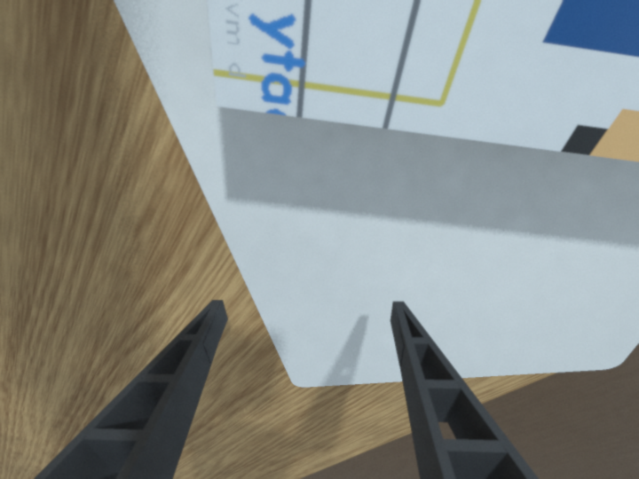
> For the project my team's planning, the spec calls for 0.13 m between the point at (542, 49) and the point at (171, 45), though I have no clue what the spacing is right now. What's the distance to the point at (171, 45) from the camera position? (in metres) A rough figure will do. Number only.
0.09
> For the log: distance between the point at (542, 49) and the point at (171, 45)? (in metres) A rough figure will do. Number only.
0.1
